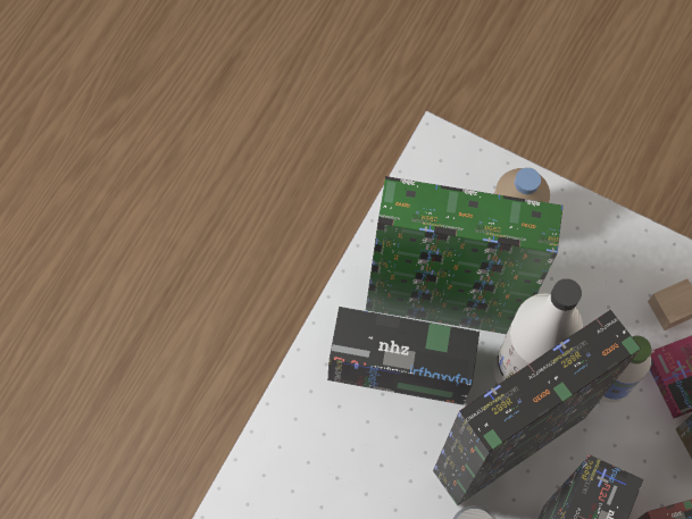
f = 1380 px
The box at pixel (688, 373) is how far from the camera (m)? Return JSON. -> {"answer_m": 1.71}
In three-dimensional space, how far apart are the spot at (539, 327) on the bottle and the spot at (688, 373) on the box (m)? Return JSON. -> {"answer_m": 0.29}
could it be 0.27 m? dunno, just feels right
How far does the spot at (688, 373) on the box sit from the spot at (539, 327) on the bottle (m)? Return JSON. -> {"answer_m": 0.29}
